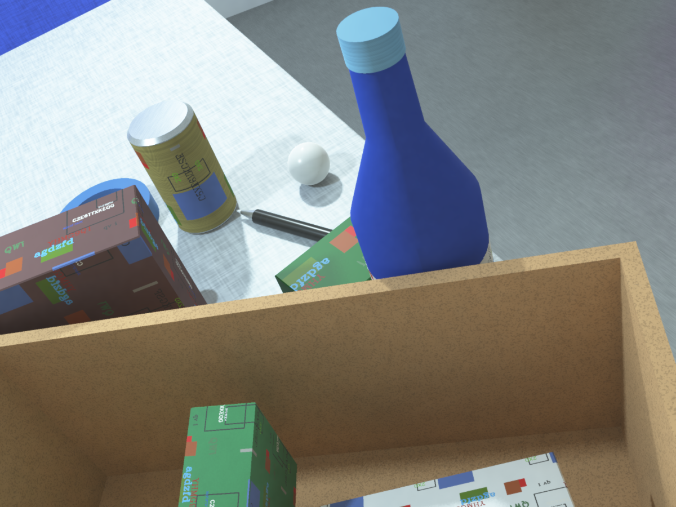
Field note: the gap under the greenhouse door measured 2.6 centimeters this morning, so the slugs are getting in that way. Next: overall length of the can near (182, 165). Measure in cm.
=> 13.3
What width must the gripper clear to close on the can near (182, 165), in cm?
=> 6.5
